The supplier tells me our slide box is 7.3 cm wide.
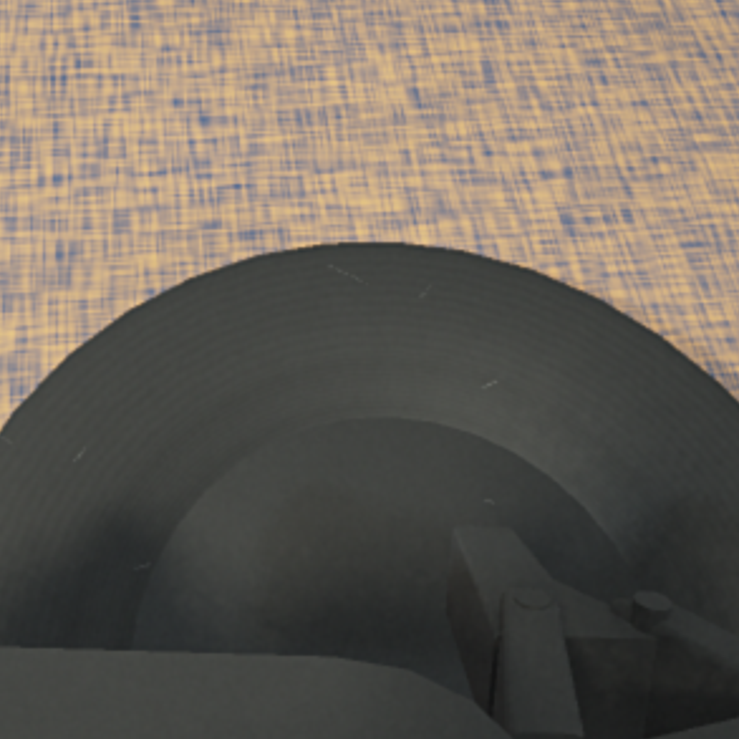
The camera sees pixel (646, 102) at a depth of 27.7 cm.
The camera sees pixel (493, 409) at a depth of 21.7 cm.
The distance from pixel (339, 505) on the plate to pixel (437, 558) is 2.5 cm.
